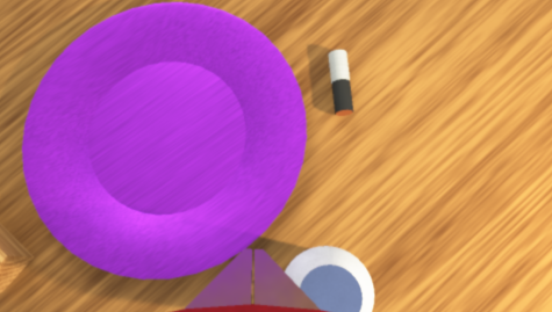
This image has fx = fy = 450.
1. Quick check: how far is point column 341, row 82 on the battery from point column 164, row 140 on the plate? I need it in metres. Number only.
0.14
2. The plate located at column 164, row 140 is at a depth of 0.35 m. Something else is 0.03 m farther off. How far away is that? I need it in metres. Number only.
0.38
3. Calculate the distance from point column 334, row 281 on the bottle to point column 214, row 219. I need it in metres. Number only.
0.14
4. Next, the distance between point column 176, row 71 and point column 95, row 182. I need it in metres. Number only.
0.11
